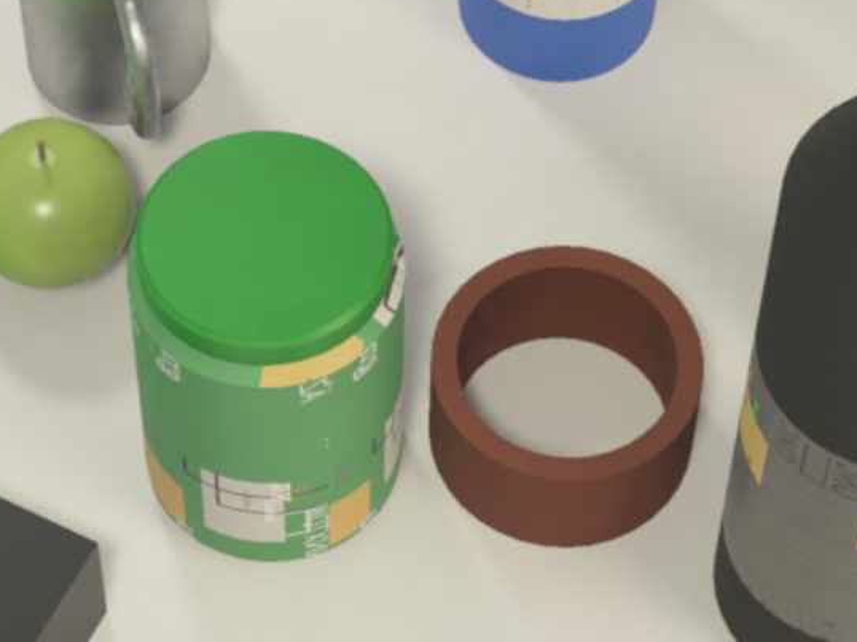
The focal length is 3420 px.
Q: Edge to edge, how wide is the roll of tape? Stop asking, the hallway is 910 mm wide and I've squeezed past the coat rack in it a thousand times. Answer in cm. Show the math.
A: Distance ≈ 116.3 cm
Edges: (431, 391), (698, 401)
Size in the image = √((698 − 431)² + (401 − 391)²) = 267 px
Physical size = distance × size in the image / focal length = 116.3 × 267 / 3420 = 9.1 cm
